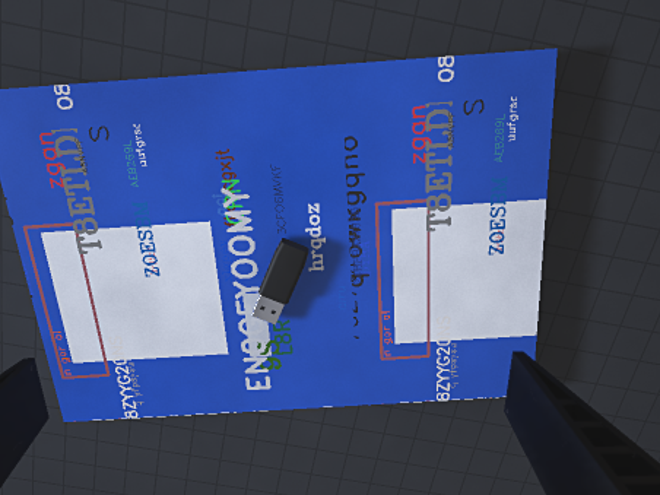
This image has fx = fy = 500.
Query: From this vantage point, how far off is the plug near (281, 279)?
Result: 0.219 m
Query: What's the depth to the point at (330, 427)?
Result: 0.269 m
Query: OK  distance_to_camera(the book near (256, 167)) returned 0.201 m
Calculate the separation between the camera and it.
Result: 0.201 m
